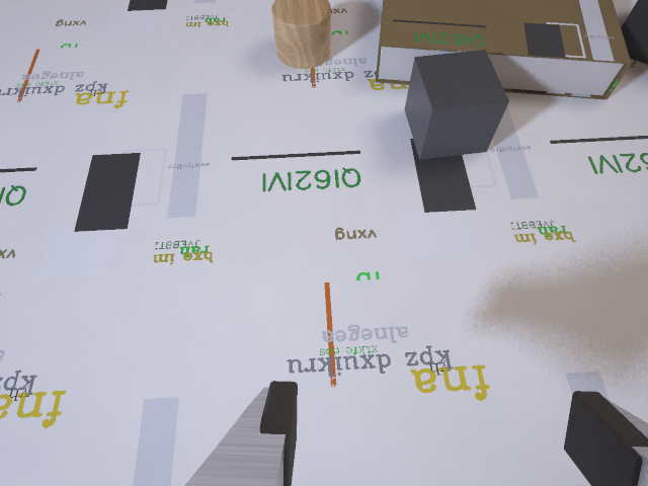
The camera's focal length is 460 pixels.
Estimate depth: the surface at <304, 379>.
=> 0.179 meters
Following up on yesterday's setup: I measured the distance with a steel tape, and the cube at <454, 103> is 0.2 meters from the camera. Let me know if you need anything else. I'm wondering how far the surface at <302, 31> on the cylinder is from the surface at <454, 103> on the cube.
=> 0.093 meters
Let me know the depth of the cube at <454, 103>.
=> 0.2 meters
